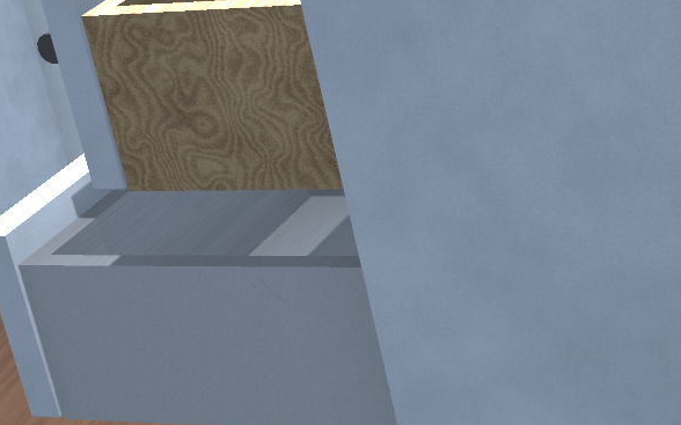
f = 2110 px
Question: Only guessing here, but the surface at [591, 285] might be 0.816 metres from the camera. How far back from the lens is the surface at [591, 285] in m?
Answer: Depth: 0.608 metres.

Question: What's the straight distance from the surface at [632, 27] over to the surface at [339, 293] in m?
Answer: It comes to 0.154 metres.

